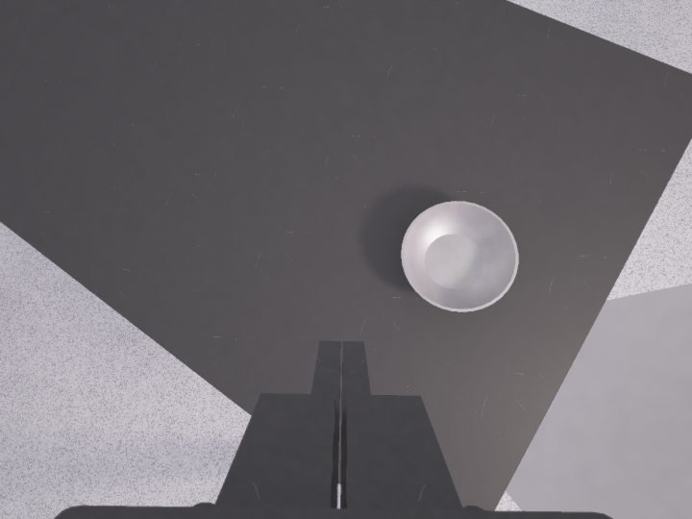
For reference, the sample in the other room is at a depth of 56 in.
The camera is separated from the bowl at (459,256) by 17 in.
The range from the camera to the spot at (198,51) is 22 in.
